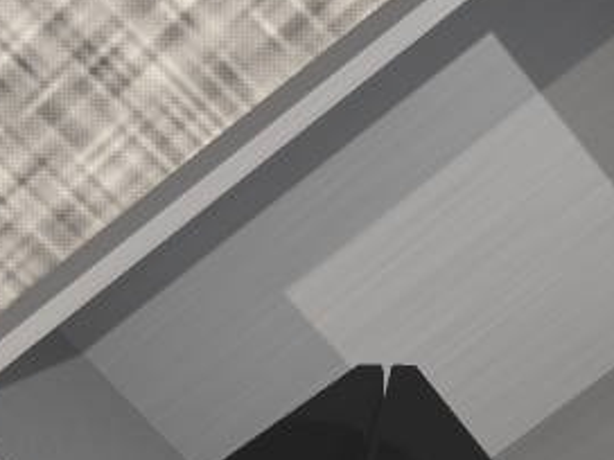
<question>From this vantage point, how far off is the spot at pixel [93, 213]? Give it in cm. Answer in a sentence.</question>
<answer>In camera coordinates, the spot at pixel [93, 213] has a depth of 25.5 centimetres.</answer>
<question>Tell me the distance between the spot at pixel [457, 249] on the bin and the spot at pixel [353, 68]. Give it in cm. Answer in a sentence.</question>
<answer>The Euclidean distance from the spot at pixel [457, 249] on the bin to the spot at pixel [353, 68] measures 7.1 centimetres.</answer>
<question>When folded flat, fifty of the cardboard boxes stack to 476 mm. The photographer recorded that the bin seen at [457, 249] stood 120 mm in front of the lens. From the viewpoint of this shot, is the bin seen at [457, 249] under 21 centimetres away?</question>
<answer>Yes</answer>
